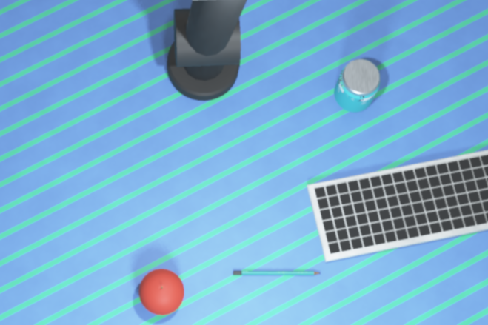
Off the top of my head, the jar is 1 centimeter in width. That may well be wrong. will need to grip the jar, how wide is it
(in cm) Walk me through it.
Distance from the camera ≈ 232.3 cm
Endpoints: (339, 76), (375, 94)
Span in the image = √((375 − 339)² + (94 − 76)²) = 40 px
Focal length ≈ 1420 px
Real span = distance from the camera × span in the image / focal length = 232.3 × 40 / 1420 = 6.5 cm
